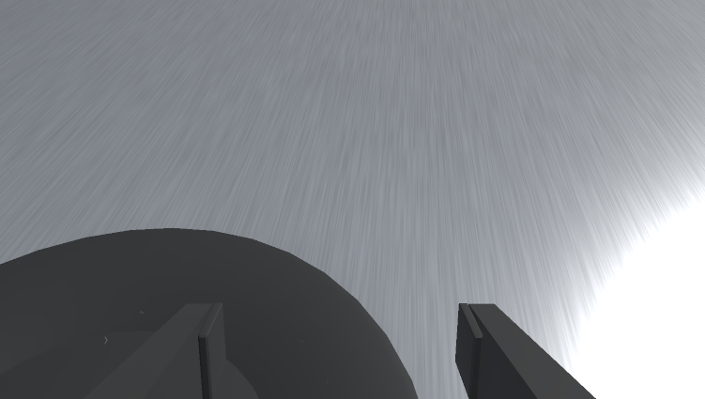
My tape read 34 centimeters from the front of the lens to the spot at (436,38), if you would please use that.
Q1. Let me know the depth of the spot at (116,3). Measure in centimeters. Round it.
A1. 41 centimeters.

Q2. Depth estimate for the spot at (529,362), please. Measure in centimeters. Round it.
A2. The camera is 9 centimeters from the spot at (529,362).

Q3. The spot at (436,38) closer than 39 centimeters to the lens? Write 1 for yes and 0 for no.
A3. 1

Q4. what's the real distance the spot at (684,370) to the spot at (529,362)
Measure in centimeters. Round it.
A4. 9 centimeters

